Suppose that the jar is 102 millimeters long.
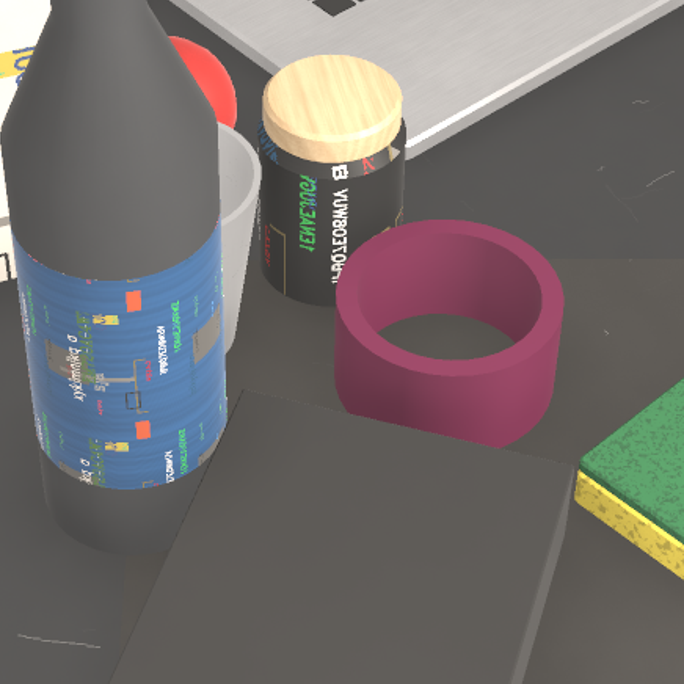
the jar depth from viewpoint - 791 millimeters
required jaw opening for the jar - 56 millimeters
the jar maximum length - 102 millimeters
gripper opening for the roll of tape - 86 millimeters
